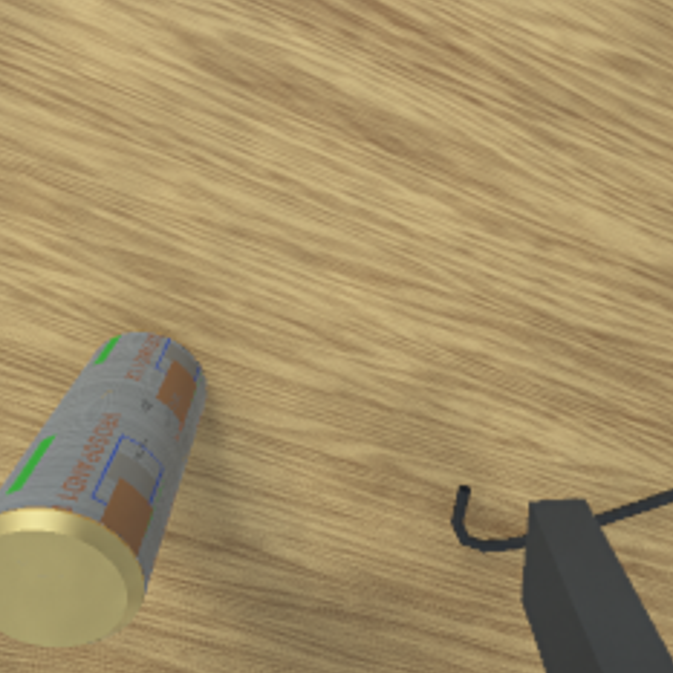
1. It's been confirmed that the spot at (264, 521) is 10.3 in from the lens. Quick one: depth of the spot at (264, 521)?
10.3 in.
